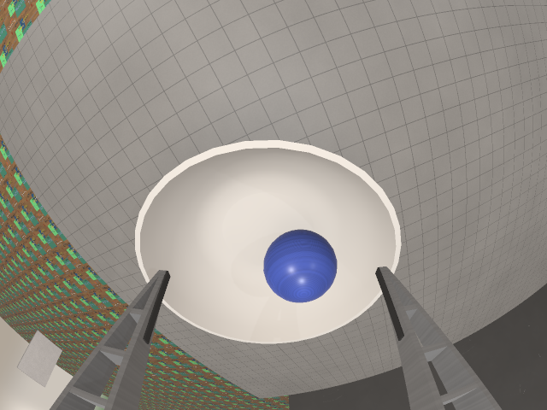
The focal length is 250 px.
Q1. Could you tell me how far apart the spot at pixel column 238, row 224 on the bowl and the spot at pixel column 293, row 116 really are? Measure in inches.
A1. 2.9

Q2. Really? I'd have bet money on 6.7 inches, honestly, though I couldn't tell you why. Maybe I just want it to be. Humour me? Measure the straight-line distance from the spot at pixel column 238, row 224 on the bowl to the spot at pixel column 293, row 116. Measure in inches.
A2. 2.9

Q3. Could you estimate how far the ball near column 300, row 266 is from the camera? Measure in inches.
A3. 4.8

